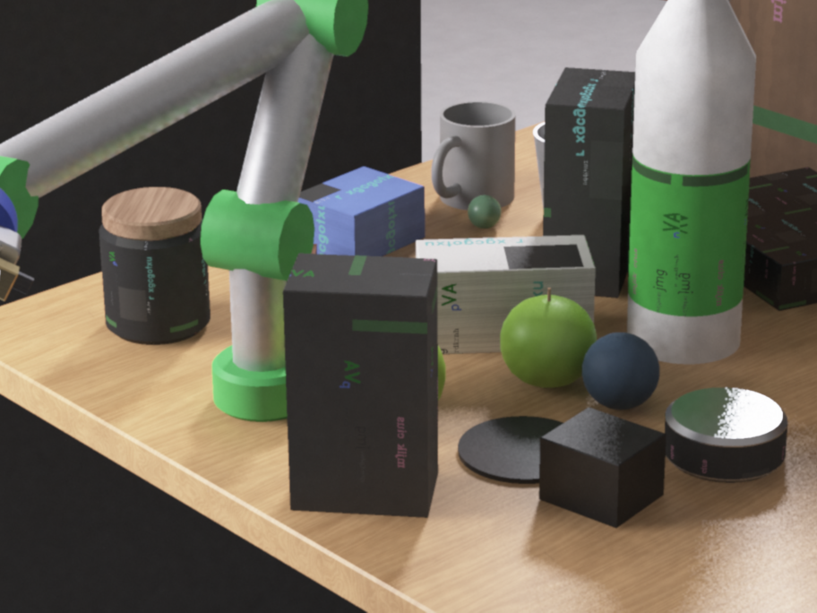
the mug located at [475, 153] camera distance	203 cm
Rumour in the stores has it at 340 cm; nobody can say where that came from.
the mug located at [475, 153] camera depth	203 cm
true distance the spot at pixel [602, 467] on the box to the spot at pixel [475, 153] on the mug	56 cm
